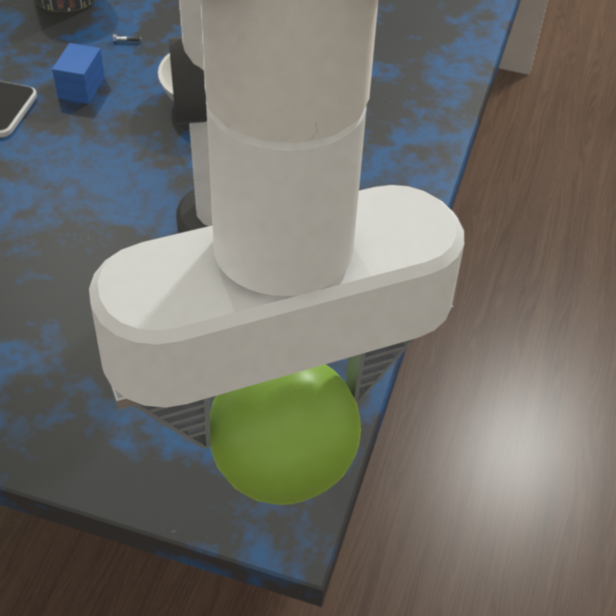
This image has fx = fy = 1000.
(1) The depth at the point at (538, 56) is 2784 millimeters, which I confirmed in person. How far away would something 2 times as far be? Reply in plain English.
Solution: Going by the figure you gave, it's 5568 millimeters.
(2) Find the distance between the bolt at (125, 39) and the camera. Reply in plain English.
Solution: 1397 millimeters from the camera.
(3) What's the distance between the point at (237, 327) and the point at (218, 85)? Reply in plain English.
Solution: 109 millimeters
